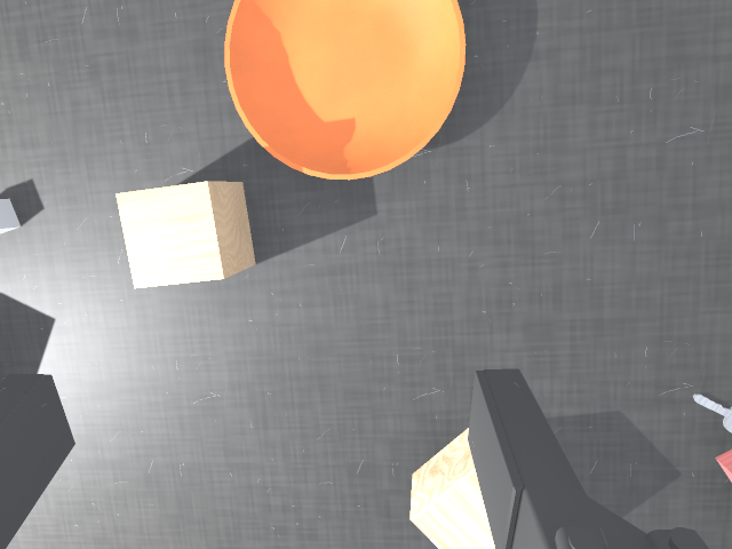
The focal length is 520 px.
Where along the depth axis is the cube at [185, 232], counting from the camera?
The cube at [185, 232] sits 28.6cm from the camera.

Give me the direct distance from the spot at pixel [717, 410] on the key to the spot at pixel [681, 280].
A string stretched from the spot at pixel [717, 410] on the key to the spot at pixel [681, 280] would measure 8.5cm.

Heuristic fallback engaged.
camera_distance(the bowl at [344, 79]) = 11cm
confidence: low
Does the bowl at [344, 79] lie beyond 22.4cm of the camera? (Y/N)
Y.

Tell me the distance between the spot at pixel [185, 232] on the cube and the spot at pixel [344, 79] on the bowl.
Measured in 3D, the distance from the spot at pixel [185, 232] on the cube to the spot at pixel [344, 79] on the bowl is 13.1cm.

